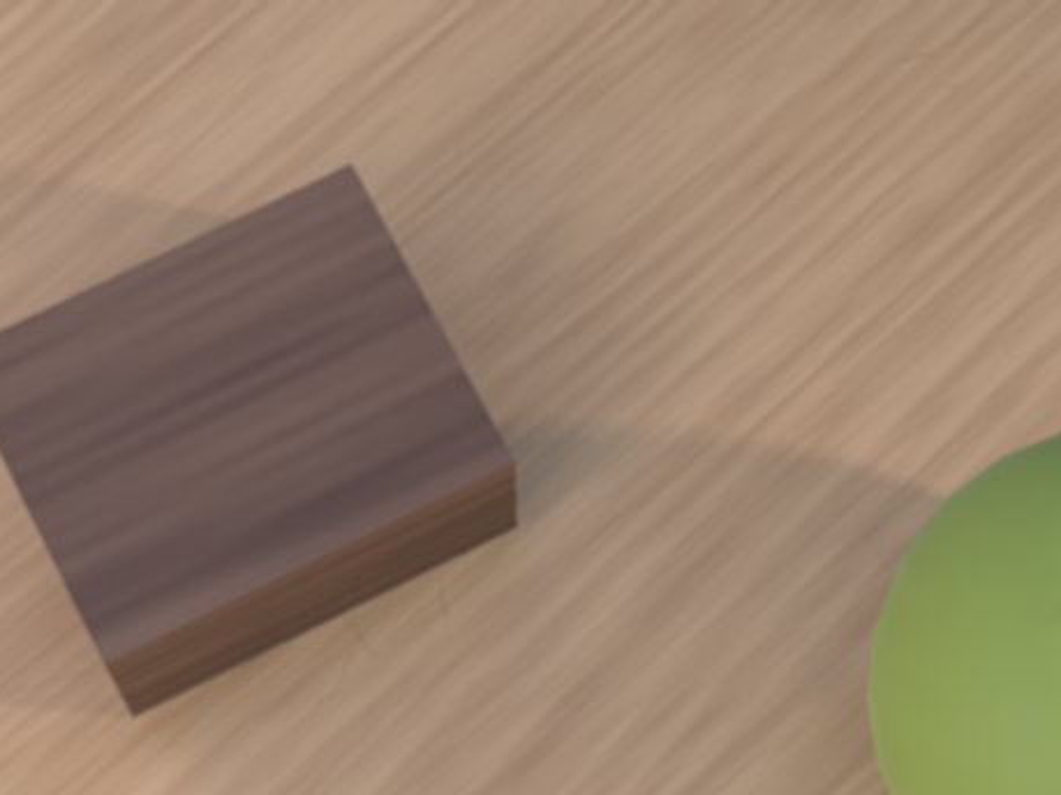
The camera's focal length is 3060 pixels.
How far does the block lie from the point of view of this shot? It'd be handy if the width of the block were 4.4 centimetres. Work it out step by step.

Actual size: about 5.8 cm
Opposite edges: (42, 535), (444, 337)
Apparent size = sqrt((444 - 42)^2 + (535 - 337)^2) = 448 px
Distance = focal length * actual size / apparent size = 3060 * 5.8 / 448 = 39.6 cm
